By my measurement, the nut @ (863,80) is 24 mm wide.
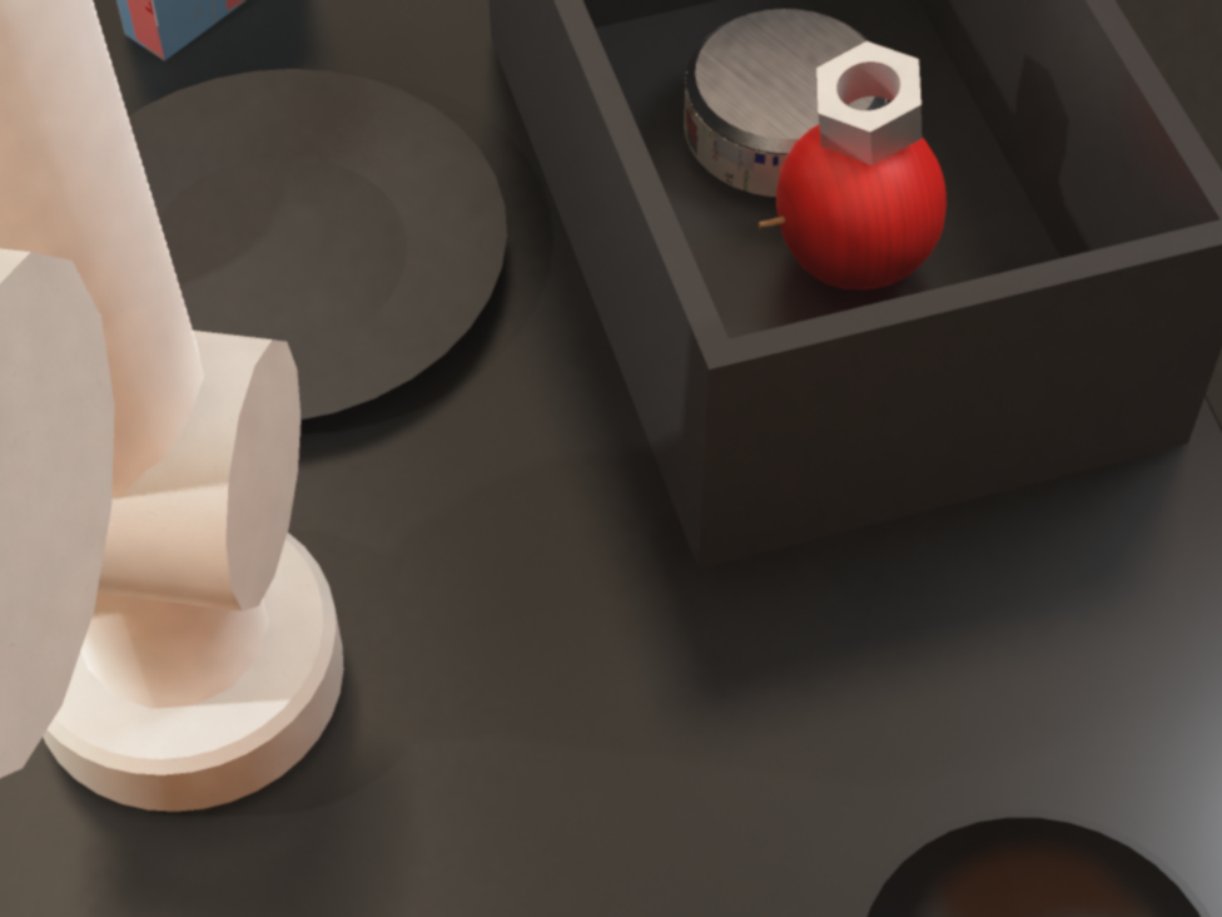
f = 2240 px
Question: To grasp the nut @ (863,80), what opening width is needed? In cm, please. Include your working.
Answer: Real span = 2.4 cm (given)
There's nothing to calculate: the width is 2.4 cm.
